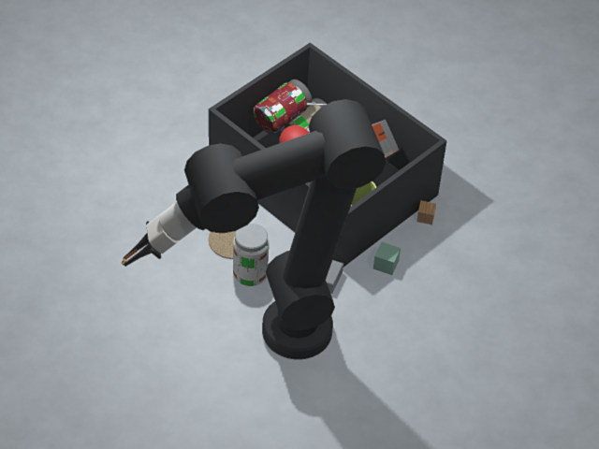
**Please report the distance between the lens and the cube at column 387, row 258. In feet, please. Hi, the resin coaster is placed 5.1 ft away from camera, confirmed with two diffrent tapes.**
10.5 ft.

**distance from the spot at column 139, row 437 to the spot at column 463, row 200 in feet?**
2.9 ft.

